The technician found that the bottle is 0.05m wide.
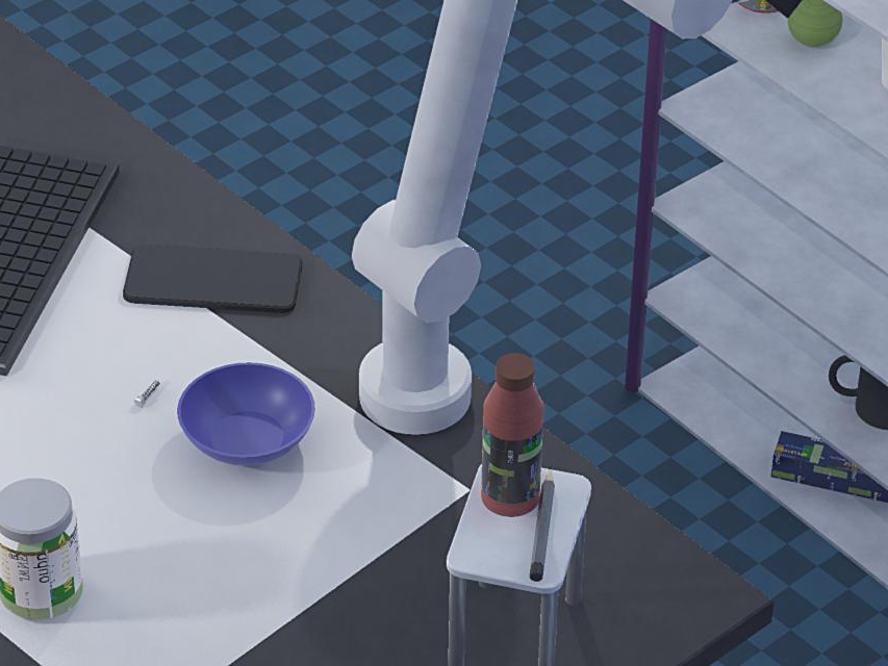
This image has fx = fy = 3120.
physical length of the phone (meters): 0.17
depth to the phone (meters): 3.18
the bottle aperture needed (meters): 0.05
